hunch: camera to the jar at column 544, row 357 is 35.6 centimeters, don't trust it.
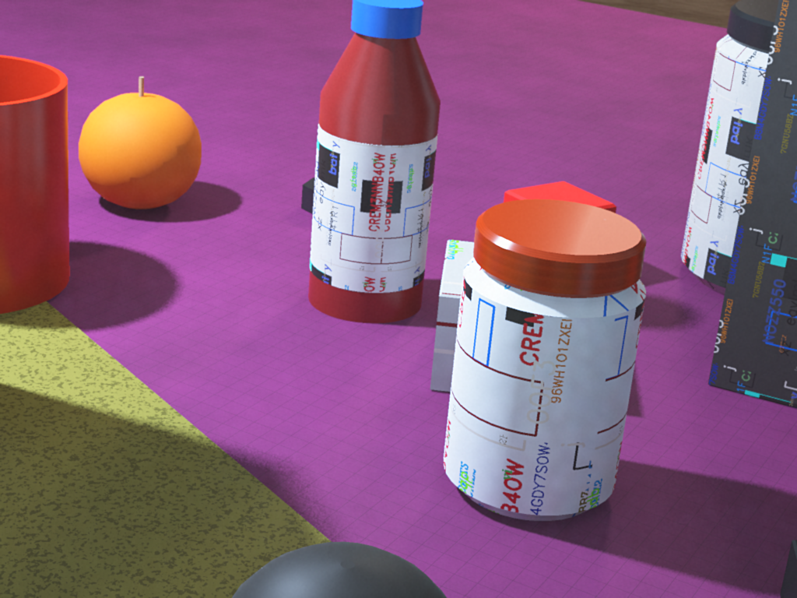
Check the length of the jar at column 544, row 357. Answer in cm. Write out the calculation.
Depth ≈ 49.5 cm
Edge pixels: (529, 519), (563, 201)
Apparent span = √((563 - 529)² + (519 - 201)²) = 320 px
Focal length ≈ 1430 px
Actual span = depth · apparent span / focal length = 49.5 · 320 / 1430 = 11.1 cm
